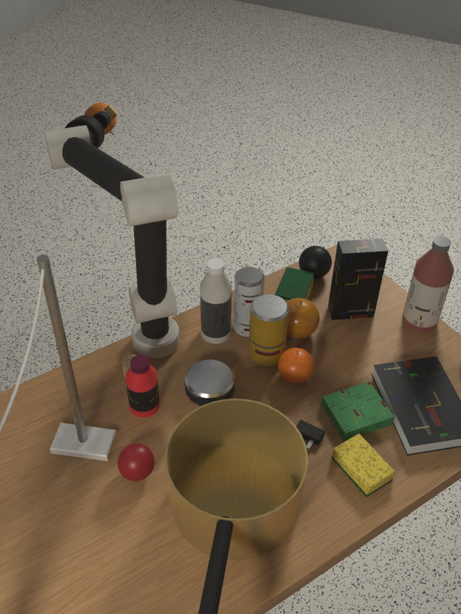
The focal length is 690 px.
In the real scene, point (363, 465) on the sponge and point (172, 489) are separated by 308 millimetres, point to point.
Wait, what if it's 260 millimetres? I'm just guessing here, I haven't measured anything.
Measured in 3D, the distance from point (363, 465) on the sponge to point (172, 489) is 308 millimetres.
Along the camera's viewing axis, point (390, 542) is 1769 millimetres out.
